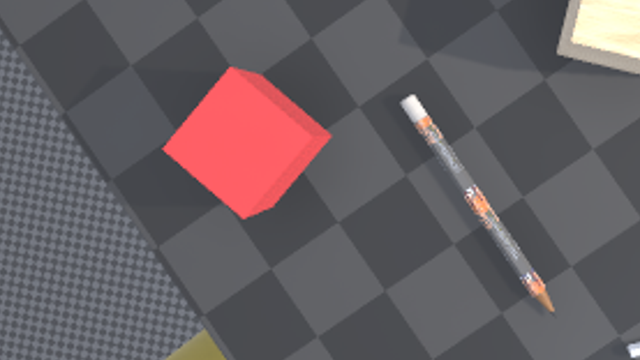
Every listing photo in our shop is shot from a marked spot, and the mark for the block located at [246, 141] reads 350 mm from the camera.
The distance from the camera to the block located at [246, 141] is 350 mm.
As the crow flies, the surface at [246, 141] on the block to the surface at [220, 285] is 98 mm.
